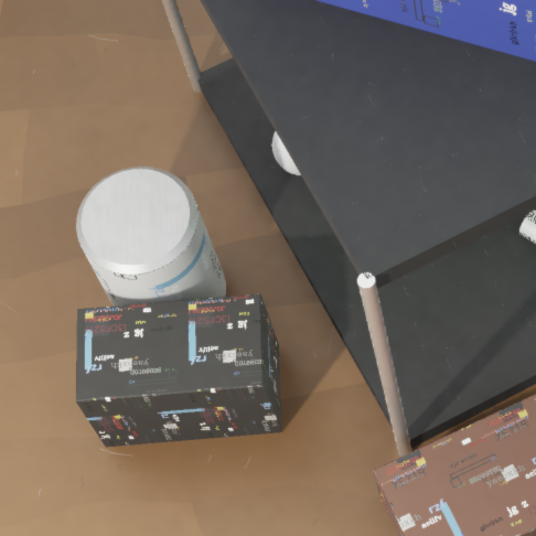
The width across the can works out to 71 mm.
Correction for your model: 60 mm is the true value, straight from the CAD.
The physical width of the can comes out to 60 mm.
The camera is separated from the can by 917 mm.
